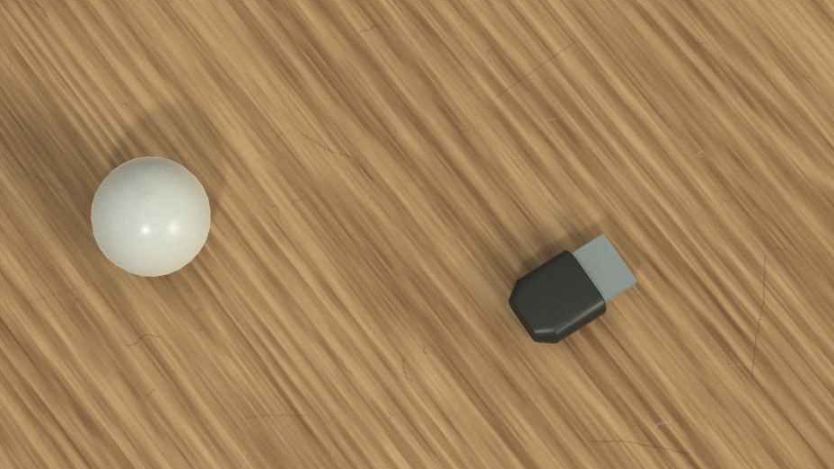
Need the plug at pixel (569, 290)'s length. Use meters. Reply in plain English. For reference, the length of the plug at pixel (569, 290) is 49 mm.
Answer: I'll go with the given 0.049 m.
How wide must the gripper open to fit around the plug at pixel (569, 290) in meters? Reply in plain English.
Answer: 0.03 m wide.
